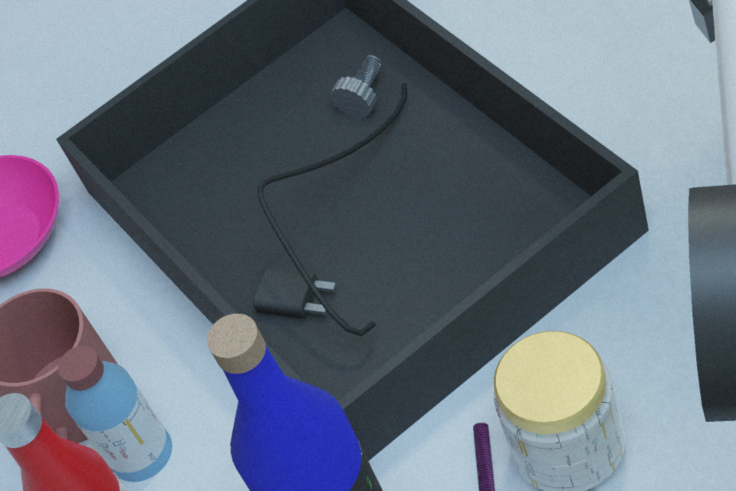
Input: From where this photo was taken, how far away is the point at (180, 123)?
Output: 145.4 cm
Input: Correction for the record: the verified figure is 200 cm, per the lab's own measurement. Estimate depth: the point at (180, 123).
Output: 200 cm
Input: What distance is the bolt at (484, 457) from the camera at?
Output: 160.9 cm
